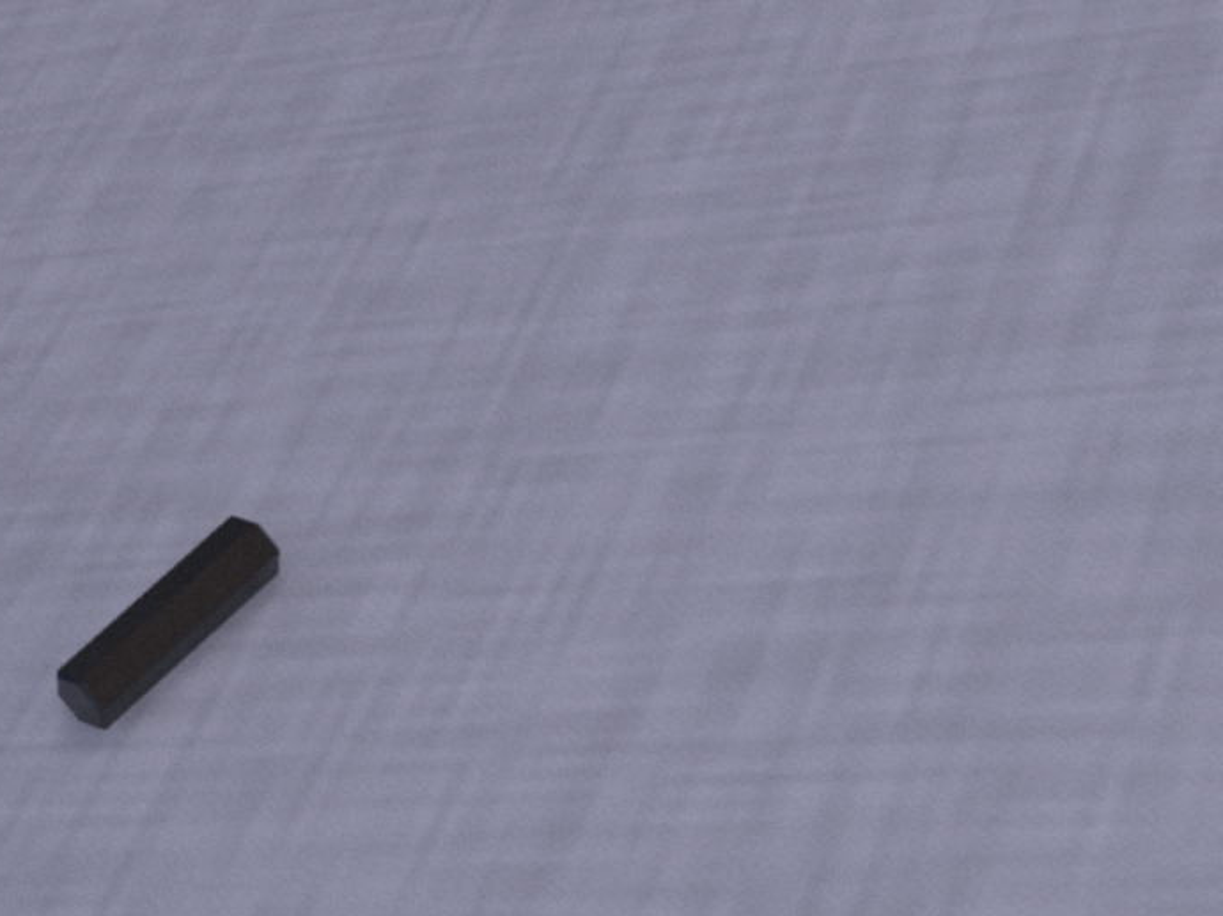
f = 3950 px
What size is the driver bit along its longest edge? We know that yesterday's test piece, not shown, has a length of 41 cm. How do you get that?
Distance from the camera: about 47.5 cm
Edges: (71, 709), (265, 533)
Span in the image = sqrt((265 - 71)^2 + (709 - 533)^2) = 262 px
Real span = distance from the camera * span in the image / focal length = 47.5 * 262 / 3950 = 3.2 cm
